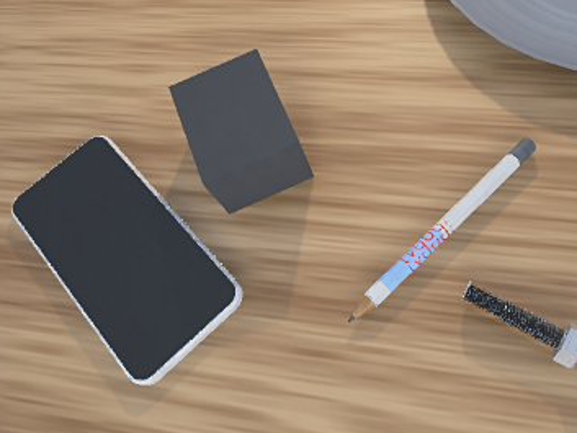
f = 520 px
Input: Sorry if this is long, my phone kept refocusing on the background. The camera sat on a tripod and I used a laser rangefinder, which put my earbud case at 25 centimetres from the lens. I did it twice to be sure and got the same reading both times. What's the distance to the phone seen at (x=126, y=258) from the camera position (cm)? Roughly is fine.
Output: 32 centimetres.
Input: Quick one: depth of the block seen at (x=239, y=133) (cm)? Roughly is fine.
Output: 29 centimetres.
